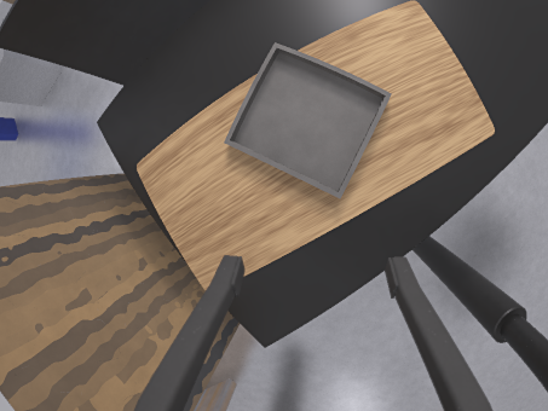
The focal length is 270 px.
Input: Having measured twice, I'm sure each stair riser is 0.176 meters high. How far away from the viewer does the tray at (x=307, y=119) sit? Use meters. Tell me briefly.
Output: Close to 0.381 meters.
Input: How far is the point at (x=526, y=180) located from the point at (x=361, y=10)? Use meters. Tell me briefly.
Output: Just about 1.202 meters.
